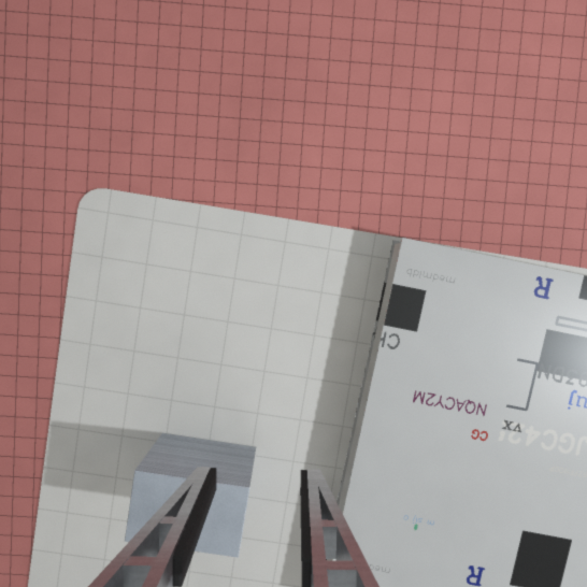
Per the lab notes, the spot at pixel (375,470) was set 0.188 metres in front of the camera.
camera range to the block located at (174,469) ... 0.171 metres
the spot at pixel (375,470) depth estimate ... 0.188 metres
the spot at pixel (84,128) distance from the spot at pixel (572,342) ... 0.224 metres
